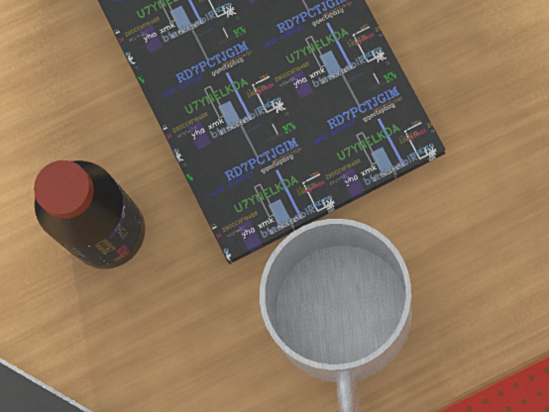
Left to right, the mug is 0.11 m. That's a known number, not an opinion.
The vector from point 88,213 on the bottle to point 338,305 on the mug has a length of 0.22 m.
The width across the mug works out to 0.11 m.
